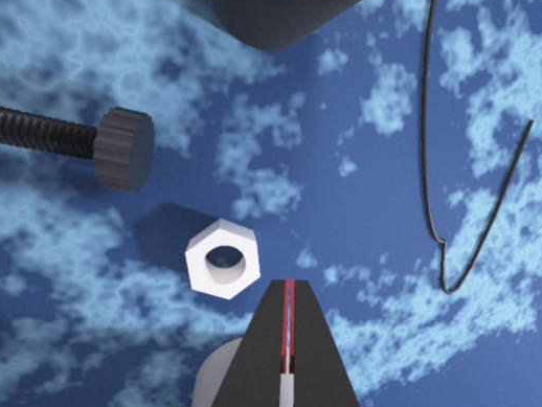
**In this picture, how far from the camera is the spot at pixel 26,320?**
16.5 cm

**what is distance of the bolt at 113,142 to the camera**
11.5 cm

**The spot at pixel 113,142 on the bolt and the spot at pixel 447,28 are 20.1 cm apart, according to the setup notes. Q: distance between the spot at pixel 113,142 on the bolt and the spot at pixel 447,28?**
20.1 cm

